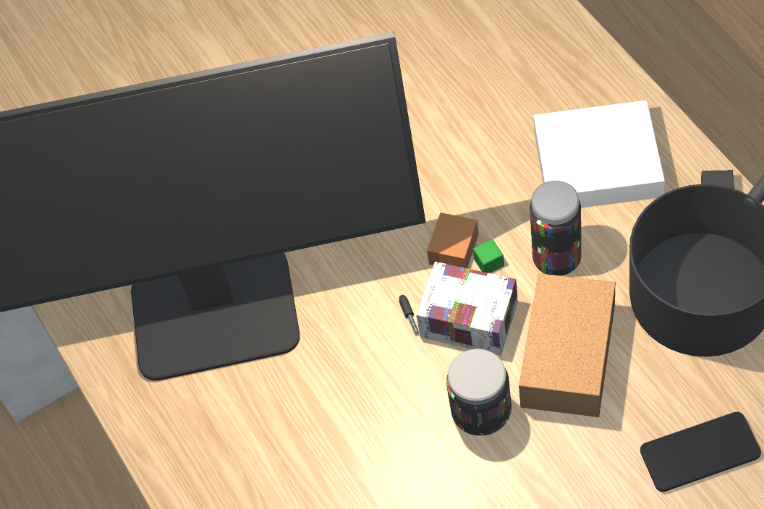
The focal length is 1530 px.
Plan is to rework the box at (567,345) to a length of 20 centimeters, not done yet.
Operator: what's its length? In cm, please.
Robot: 18cm
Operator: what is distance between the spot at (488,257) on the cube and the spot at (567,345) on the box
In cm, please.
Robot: 19cm
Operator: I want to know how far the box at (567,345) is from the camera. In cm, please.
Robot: 196cm
